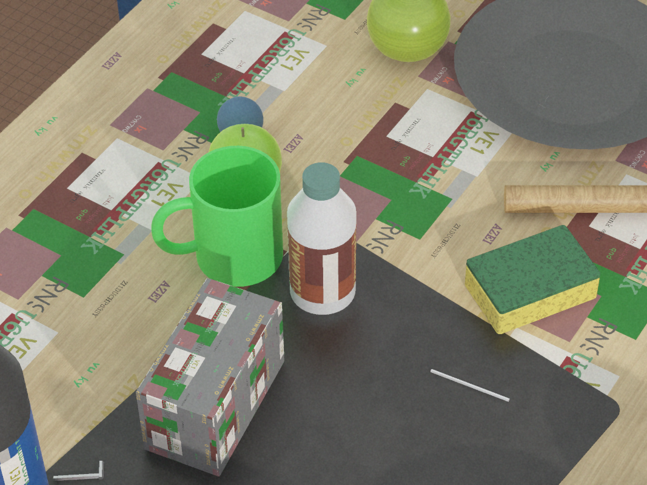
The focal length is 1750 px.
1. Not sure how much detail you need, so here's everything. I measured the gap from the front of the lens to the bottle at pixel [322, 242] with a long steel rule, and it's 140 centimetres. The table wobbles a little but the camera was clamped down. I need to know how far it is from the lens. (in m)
1.4
